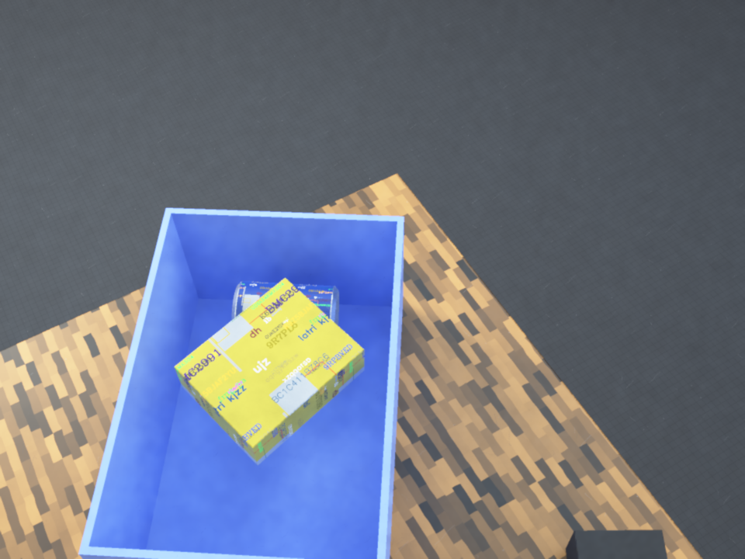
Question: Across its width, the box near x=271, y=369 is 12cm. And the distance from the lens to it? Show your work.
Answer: Physical span = 12.0 cm (given)
Edge pixels: (213, 418), (327, 316)
Span in pixels = √((327 - 213)² + (418 - 316)²) = 153 px
Focal length ≈ 890 px
Depth = focal length × physical span / span in pixels = 890 × 12.0 / 153 = 69.8 cm
